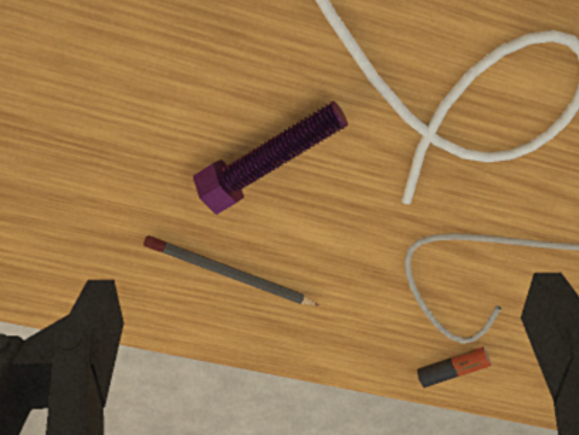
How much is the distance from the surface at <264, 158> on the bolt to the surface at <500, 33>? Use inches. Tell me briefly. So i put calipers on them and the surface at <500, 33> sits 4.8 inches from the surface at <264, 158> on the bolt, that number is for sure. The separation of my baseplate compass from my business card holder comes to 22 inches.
I get 4.8 inches.
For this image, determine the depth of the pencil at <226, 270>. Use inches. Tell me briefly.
The camera is 15.7 inches from the pencil at <226, 270>.
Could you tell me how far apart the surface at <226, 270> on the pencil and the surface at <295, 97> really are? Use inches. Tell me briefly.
It comes to 4.6 inches.
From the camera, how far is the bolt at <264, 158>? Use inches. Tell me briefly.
It's 13.3 inches away.
